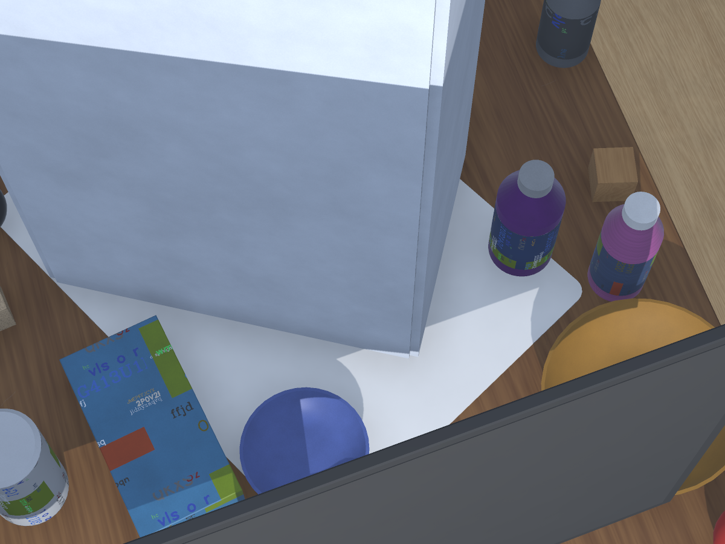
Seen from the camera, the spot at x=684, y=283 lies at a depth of 51.1 in.
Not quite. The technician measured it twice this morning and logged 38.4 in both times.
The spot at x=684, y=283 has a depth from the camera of 38.4 in.
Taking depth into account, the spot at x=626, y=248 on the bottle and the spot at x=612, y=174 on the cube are 3.7 in apart.
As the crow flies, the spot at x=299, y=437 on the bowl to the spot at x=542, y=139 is 11.3 in.
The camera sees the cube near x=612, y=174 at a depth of 38.6 in.
